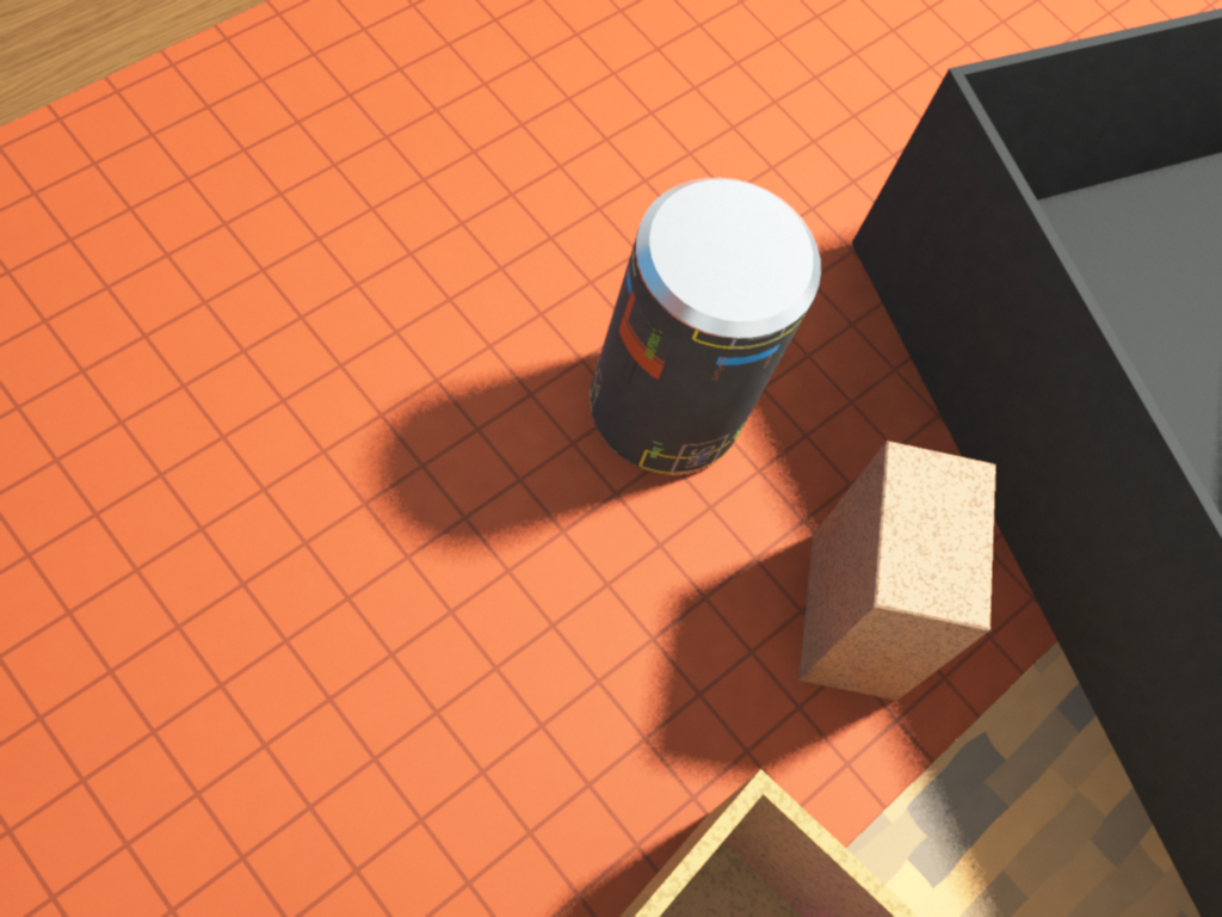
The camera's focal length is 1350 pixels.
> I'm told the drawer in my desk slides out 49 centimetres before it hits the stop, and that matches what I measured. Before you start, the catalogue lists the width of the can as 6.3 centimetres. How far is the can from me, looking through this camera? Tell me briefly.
46.2 centimetres from the camera.
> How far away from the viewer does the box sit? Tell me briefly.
It's 46.5 centimetres away.
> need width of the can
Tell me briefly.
Based on your figure, 6.3 centimetres.
